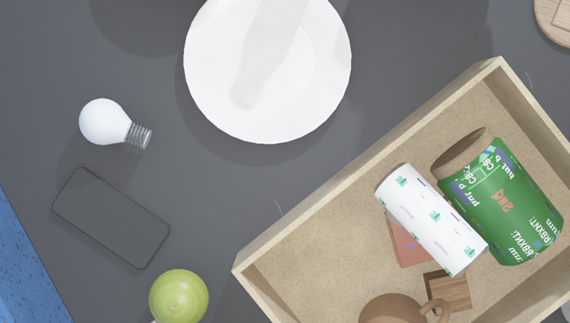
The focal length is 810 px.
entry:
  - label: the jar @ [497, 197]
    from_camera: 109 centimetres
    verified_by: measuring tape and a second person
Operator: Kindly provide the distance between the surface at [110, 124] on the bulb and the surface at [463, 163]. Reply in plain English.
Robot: Straight-line distance, the surface at [110, 124] on the bulb to the surface at [463, 163]: 50 centimetres.
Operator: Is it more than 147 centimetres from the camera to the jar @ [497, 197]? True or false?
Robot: False
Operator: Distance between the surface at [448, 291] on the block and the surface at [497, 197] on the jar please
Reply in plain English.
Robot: Measured point to point, the surface at [448, 291] on the block and the surface at [497, 197] on the jar are 18 centimetres apart.
